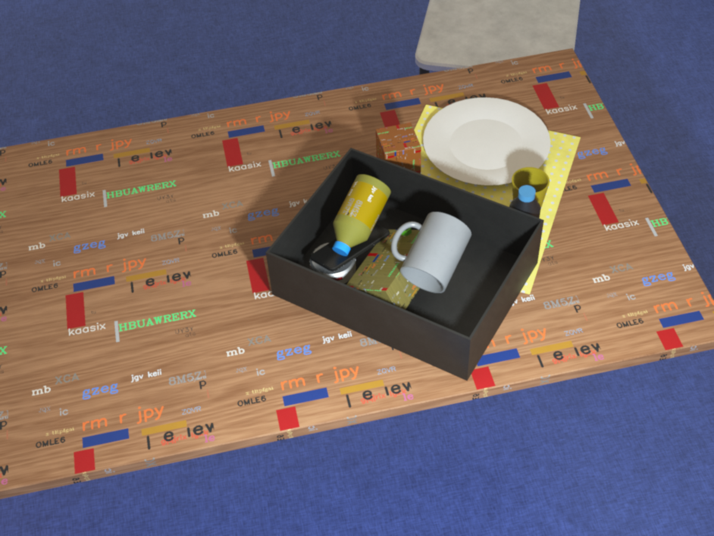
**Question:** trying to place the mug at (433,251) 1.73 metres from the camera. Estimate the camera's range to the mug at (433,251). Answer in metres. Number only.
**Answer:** 1.79

